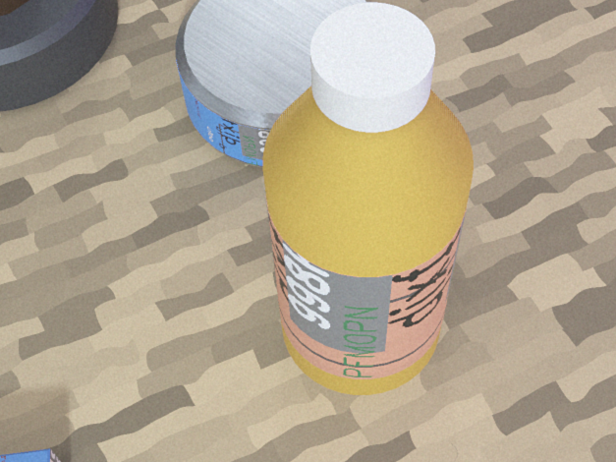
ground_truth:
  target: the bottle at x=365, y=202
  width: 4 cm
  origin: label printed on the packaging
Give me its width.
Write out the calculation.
True span ≈ 4.0 cm (your figure)
Answer: 4.0 cm
